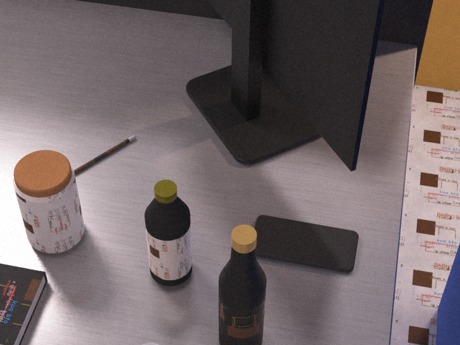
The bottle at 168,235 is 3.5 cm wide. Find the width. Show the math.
Physical size: about 3.5 cm (from the question)
Answer: 3.5 cm
